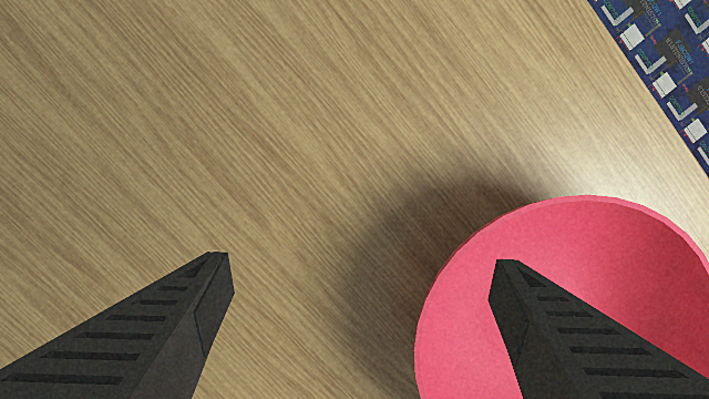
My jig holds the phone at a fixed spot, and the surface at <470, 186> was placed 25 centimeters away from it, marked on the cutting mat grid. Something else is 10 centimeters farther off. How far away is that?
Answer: 35 centimeters
